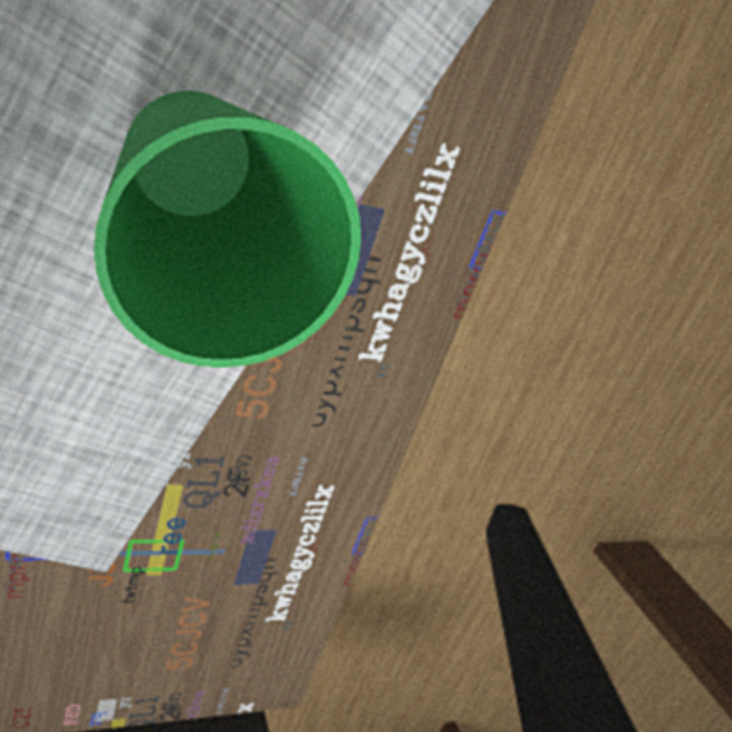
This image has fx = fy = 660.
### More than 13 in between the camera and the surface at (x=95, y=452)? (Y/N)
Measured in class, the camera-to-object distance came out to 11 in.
N

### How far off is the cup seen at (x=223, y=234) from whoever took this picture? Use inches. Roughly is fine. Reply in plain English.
The depth of the cup seen at (x=223, y=234) is 9 in.

